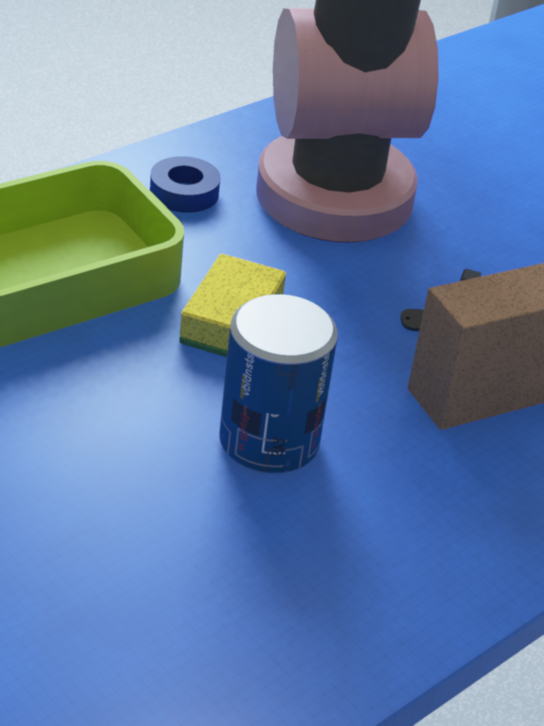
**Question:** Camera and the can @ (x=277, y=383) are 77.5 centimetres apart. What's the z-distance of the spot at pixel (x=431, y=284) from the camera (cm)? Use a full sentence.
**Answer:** In camera coordinates, the spot at pixel (x=431, y=284) has a depth of 97.6 cm.

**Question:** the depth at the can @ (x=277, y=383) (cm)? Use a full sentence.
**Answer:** The can @ (x=277, y=383) is at a depth of 77.5 cm.

